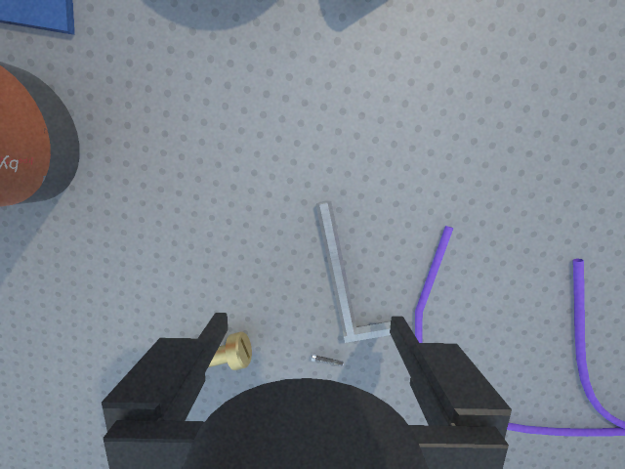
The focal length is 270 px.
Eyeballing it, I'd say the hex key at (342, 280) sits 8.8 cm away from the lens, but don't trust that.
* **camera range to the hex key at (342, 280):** 13.8 cm
